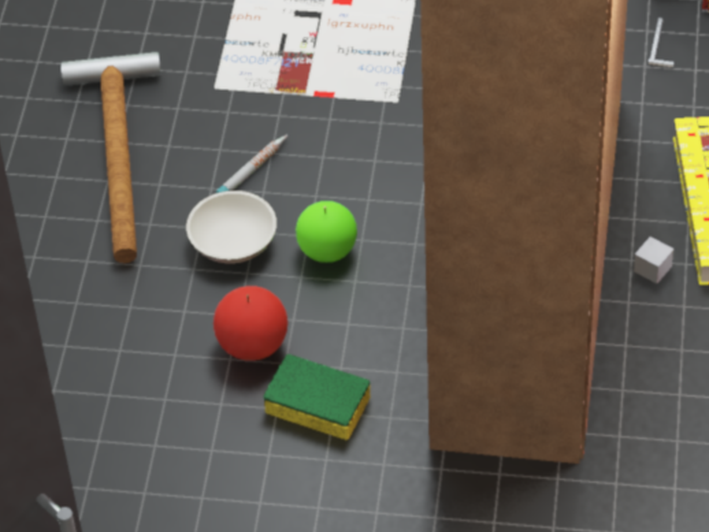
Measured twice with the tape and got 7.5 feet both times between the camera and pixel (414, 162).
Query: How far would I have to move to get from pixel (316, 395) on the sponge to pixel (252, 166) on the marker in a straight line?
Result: 0.9 feet.
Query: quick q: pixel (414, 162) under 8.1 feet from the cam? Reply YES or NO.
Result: YES.
